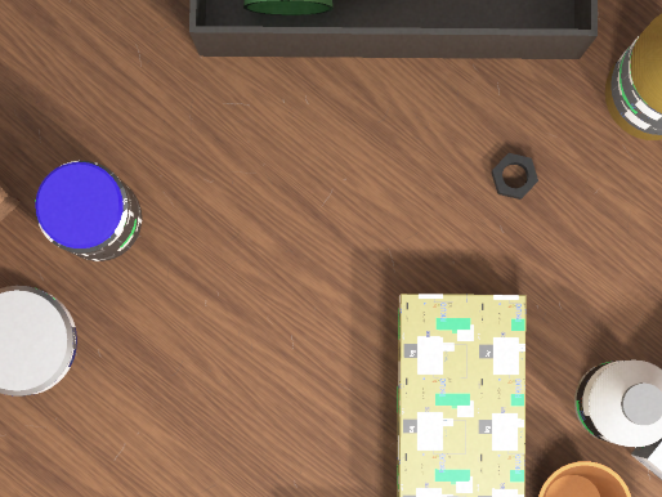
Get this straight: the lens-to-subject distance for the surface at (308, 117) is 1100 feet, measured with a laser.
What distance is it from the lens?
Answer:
I think there's been a mix-up: it looks like 5.7 feet, not 1100 feet.
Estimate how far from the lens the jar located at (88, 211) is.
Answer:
~5.2 feet
